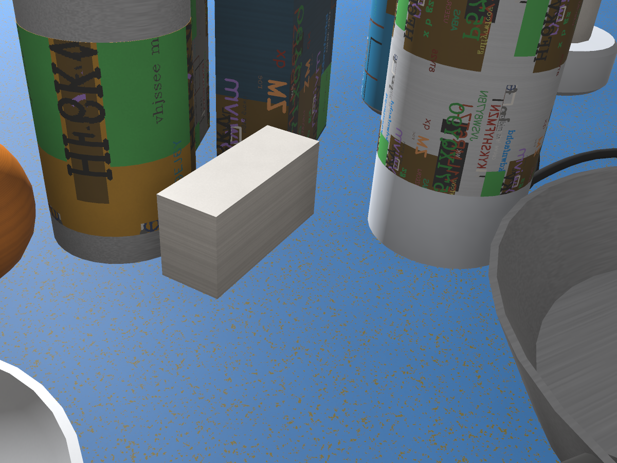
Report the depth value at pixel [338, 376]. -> 25.5cm
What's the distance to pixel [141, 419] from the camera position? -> 23.2cm
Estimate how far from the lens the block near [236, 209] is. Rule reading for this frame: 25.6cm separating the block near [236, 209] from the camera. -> 25.6cm
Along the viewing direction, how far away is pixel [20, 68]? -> 45.4cm
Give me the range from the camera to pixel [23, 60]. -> 24.8cm
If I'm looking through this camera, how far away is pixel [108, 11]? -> 22.4cm
